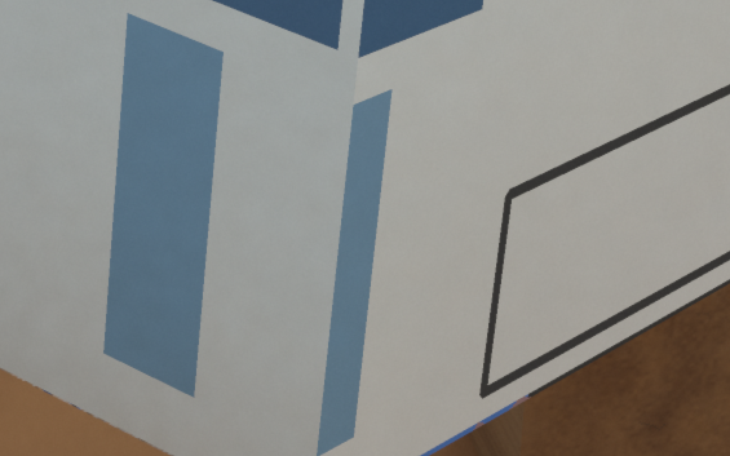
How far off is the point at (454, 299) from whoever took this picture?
0.331 meters
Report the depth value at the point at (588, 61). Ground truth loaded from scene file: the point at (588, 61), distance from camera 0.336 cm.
About 0.336 meters, going by the photo. Is 0.336 cm a typo?
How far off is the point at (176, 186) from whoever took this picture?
0.32 meters
